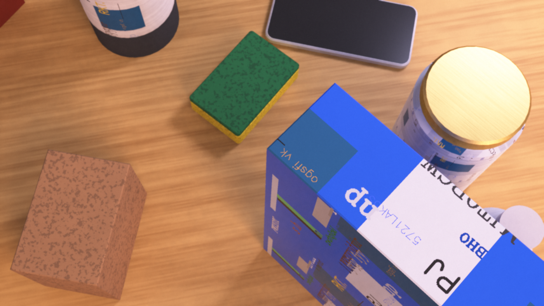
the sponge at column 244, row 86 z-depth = 0.622 meters
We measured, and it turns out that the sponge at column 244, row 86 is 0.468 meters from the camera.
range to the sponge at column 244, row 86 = 0.468 meters
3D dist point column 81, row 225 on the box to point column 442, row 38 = 0.303 meters
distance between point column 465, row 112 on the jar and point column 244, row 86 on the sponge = 0.166 meters
